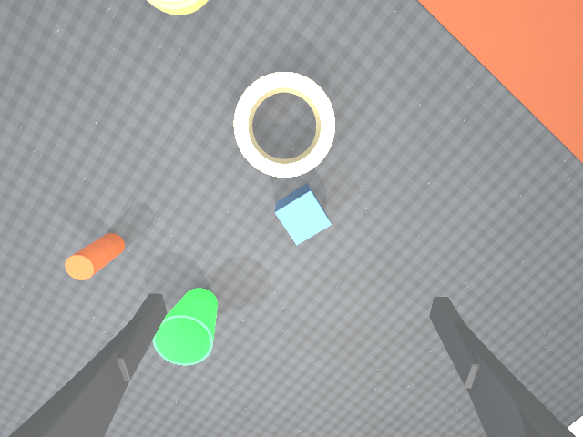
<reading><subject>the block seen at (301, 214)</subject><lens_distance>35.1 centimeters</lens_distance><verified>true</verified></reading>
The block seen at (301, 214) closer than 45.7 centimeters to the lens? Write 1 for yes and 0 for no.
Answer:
1
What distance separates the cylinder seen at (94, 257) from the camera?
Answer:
~34.4 centimeters
